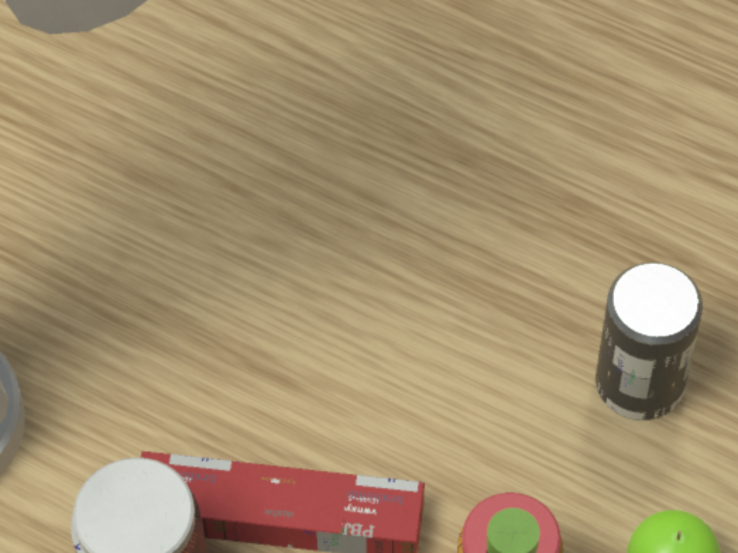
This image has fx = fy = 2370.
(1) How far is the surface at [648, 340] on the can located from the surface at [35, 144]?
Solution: Measured in 3D, the distance from the surface at [648, 340] on the can to the surface at [35, 144] is 0.53m.
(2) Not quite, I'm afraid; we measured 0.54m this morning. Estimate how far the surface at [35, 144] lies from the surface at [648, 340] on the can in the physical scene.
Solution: Between the surface at [648, 340] on the can and the surface at [35, 144], the distance is 0.54m.
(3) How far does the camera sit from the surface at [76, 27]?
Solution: In camera coordinates, the surface at [76, 27] has a depth of 1.33m.
